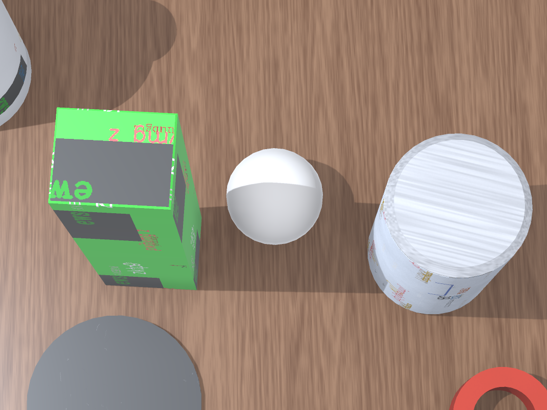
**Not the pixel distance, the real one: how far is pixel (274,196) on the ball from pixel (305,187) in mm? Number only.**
17

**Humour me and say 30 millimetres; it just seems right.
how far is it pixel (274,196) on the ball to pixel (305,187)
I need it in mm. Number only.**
17

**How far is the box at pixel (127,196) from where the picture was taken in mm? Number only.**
554

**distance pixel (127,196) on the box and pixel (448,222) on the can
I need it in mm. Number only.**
155

